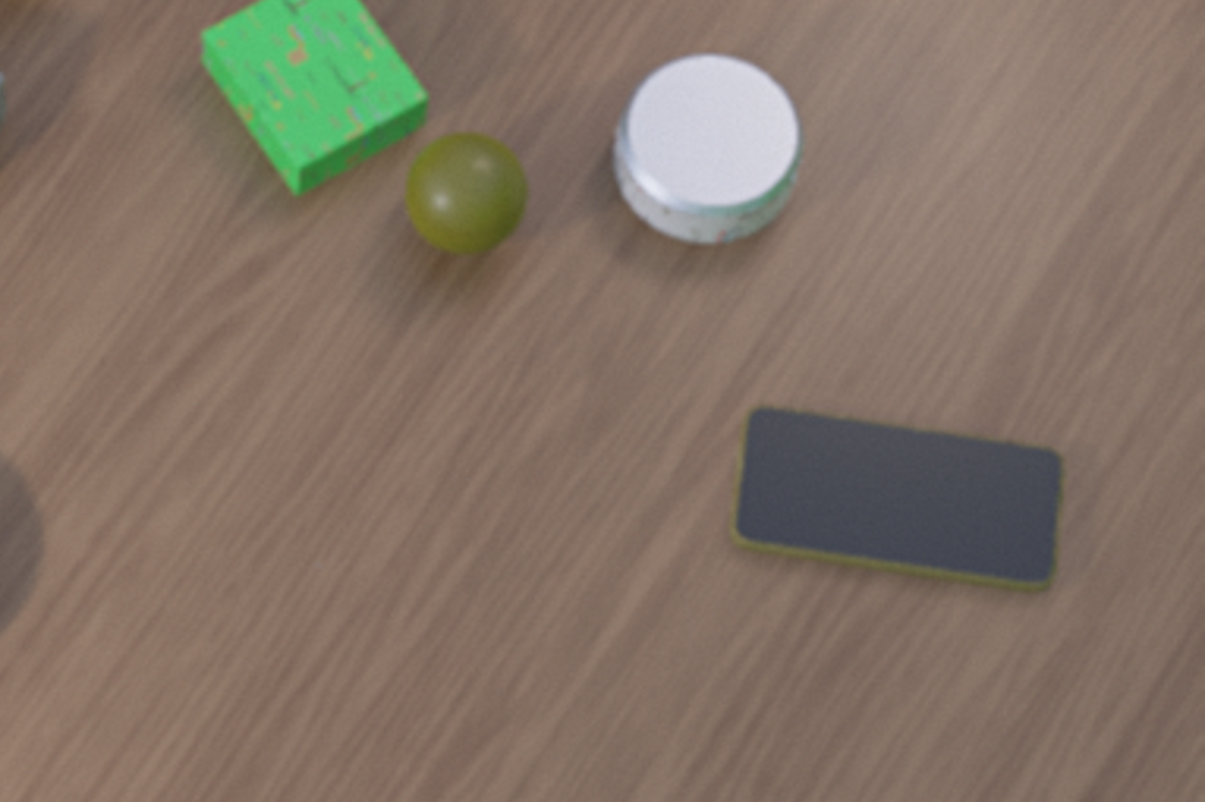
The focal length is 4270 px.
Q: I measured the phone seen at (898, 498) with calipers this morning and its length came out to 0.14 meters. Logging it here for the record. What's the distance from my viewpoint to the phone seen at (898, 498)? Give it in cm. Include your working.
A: Real size = 14.0 cm (from the question)
Endpoints: (737, 475), (1058, 522)
Size in pixels = sqrt((1058 - 737)^2 + (522 - 475)^2) = 324 px
Distance from the camera = focal length * real size / size in pixels = 4270 * 14.0 / 324 = 184.5 cm
